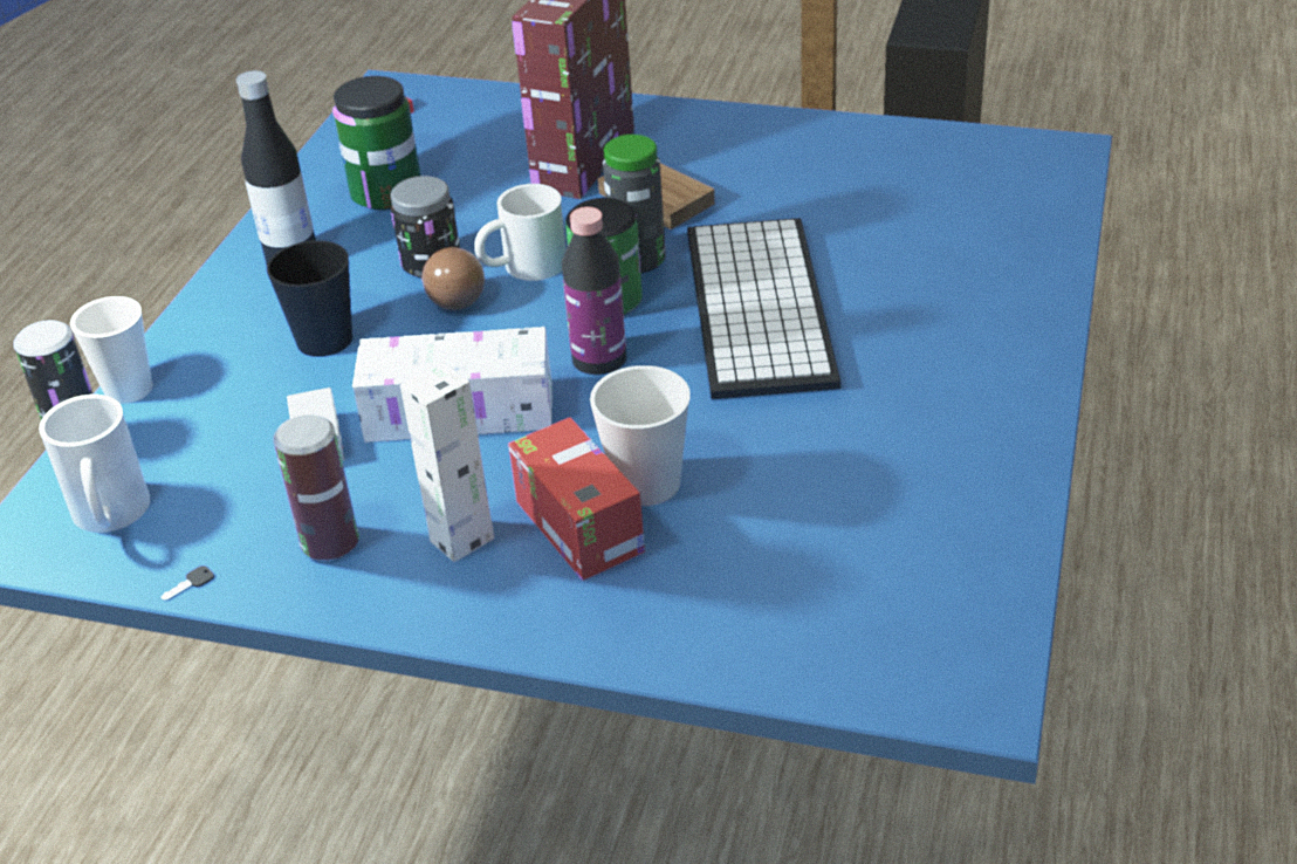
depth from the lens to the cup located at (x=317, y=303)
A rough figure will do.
1.7 metres.
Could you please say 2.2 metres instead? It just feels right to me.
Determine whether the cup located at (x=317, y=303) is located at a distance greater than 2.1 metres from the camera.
Nope.
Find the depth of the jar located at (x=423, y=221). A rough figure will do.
1.8 metres.
